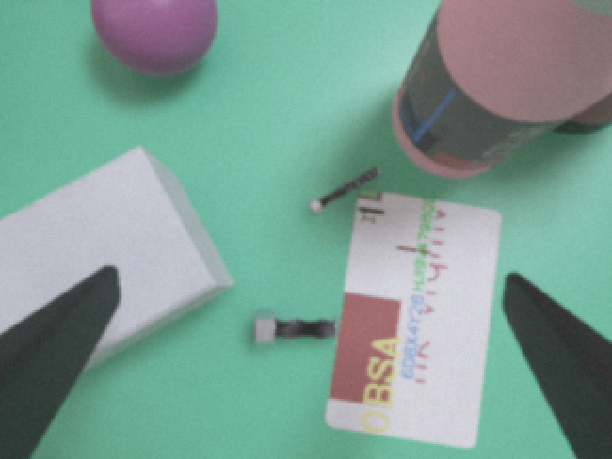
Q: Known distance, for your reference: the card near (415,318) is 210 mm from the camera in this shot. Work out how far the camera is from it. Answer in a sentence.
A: Measured from the camera, the card near (415,318) is 210 mm away.
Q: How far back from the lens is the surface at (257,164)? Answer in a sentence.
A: The distance from the camera to the surface at (257,164) is 216 mm.
